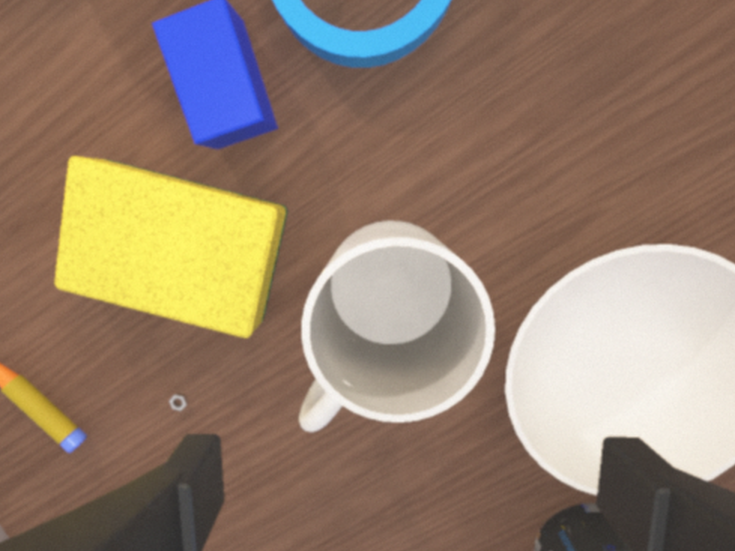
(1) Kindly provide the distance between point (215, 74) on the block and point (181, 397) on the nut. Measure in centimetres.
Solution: 19.1 cm
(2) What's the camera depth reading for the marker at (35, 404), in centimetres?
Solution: 30.8 cm
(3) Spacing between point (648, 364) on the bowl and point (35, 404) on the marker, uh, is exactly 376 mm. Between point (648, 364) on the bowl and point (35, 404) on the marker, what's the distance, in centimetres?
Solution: 37.6 cm
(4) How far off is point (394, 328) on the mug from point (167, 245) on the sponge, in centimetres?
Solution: 13.6 cm
